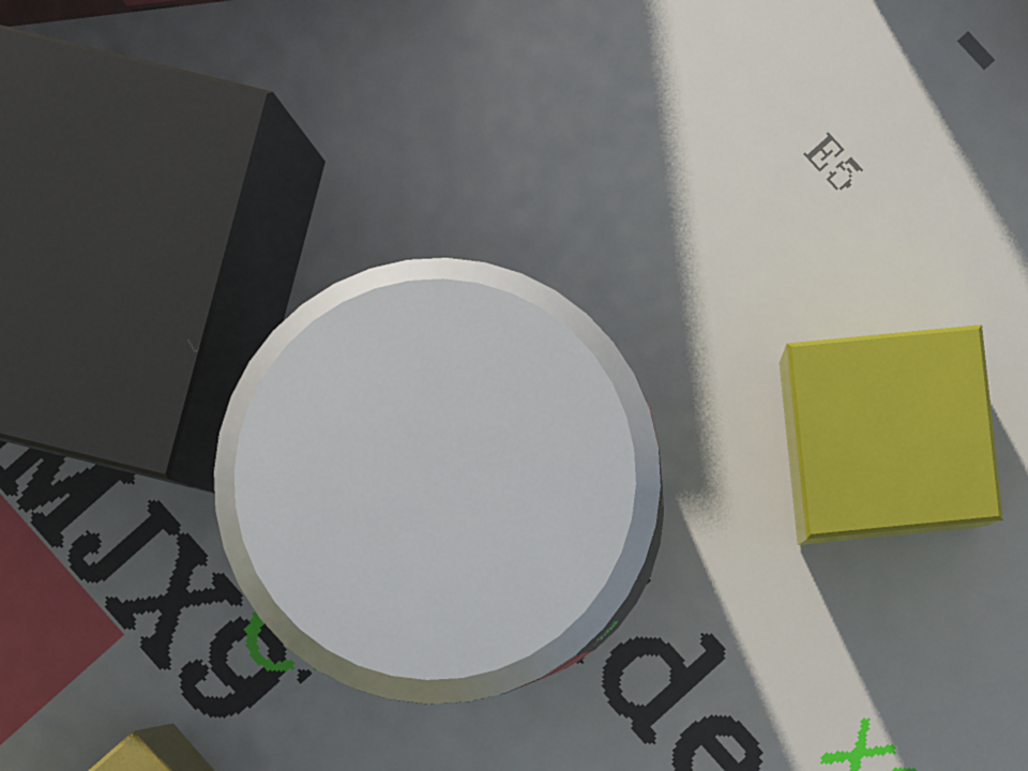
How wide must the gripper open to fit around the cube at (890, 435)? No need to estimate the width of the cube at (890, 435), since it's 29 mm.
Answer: 29 mm
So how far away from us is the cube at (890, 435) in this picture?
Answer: 354 mm
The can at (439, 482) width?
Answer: 54 mm
